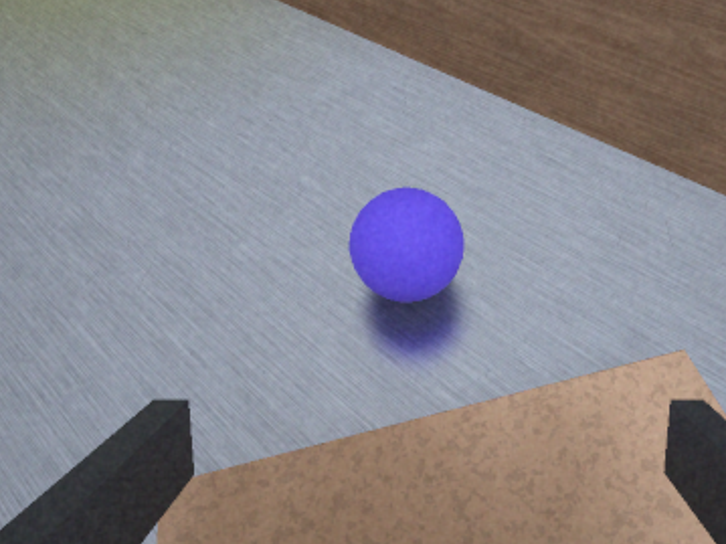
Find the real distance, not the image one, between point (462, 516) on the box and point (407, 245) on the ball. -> Approximately 111 millimetres.
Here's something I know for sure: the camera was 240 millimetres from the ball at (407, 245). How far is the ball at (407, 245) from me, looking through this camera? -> 240 millimetres.
